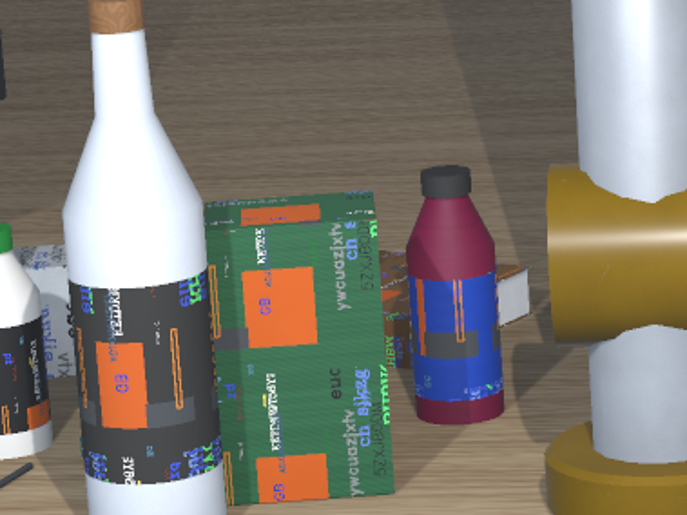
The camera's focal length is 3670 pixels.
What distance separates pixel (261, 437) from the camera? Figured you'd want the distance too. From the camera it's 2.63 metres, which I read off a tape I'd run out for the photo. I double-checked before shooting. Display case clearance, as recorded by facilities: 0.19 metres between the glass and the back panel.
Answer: 2.63 metres
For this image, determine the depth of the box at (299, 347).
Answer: 2.61 metres
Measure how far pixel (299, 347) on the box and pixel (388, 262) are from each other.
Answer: 0.53 metres
